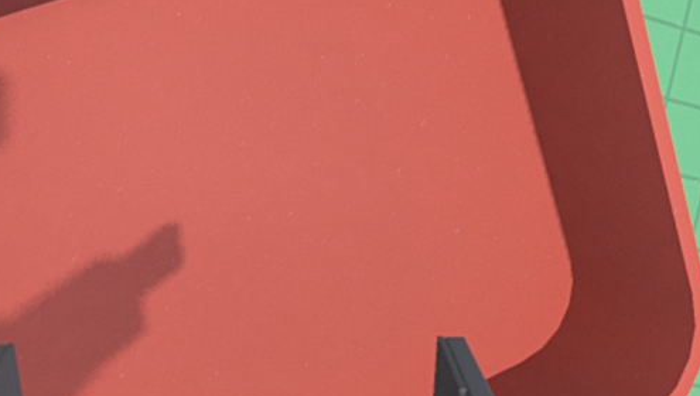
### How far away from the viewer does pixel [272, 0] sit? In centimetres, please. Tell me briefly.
28.6 cm.

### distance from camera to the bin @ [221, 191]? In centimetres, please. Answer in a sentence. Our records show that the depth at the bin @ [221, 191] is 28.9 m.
It looks closer to 28.9 cm, so I'd double-check that 28.9 m.

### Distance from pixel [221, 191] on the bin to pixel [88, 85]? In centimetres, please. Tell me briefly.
About 7.1 cm, straight-line.

